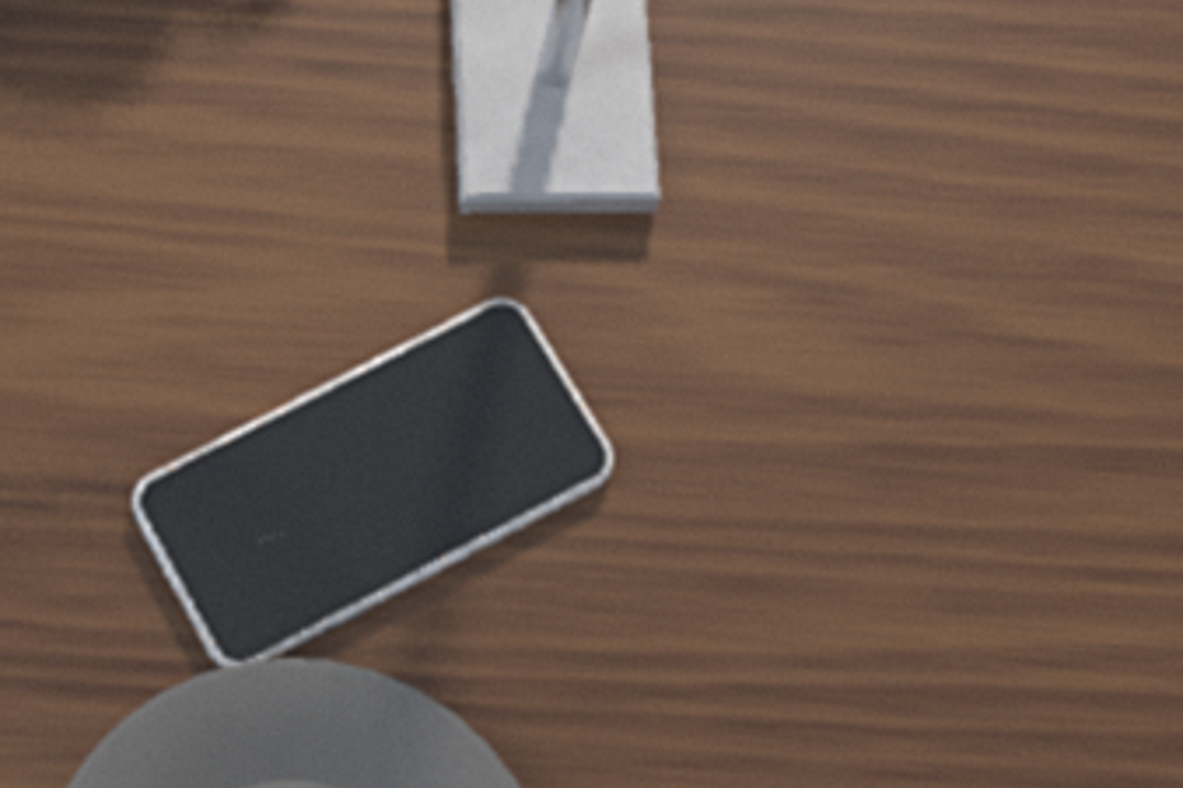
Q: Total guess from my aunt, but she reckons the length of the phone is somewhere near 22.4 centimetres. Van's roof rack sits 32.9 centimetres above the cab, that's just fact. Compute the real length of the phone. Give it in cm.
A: about 15.4 centimetres
